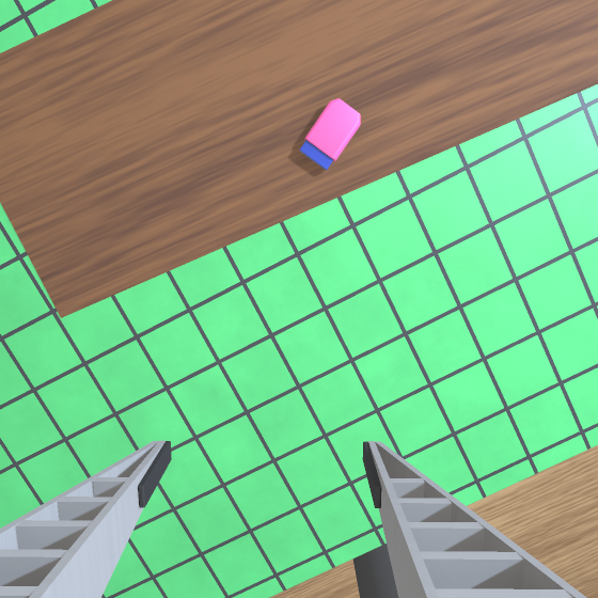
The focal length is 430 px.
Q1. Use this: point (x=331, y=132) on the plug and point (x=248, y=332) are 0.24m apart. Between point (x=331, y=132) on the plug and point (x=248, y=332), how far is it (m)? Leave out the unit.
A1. 0.24

